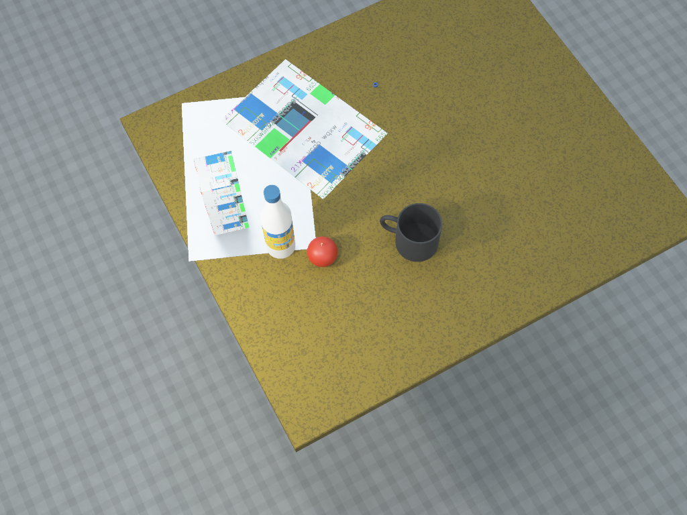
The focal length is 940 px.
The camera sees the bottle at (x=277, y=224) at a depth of 1.77 m.
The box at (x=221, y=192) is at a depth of 1.77 m.
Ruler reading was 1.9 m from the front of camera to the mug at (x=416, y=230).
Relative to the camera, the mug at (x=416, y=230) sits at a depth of 1.9 m.
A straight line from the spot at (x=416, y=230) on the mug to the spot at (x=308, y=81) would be 0.43 m long.
